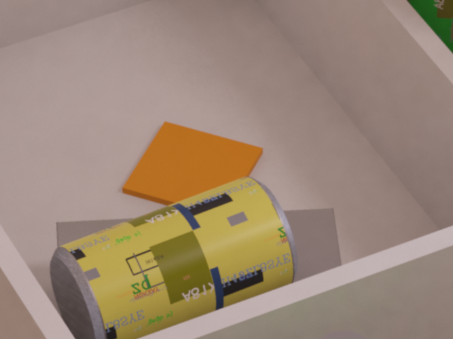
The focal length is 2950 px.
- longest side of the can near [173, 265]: 0.13 meters
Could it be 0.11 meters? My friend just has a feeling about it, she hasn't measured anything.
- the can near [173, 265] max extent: 0.13 meters
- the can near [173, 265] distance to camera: 1.57 meters
